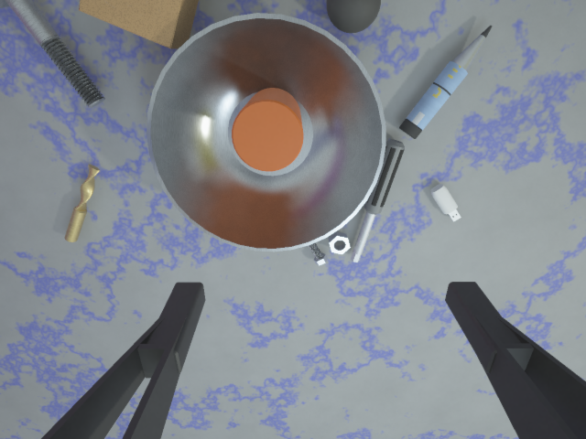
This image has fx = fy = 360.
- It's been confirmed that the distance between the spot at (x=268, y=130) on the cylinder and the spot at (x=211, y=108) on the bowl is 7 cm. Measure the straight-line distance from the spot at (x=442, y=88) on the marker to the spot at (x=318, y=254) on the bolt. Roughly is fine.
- About 14 cm.
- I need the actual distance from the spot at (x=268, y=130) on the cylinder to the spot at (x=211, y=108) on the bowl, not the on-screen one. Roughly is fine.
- 7 cm.
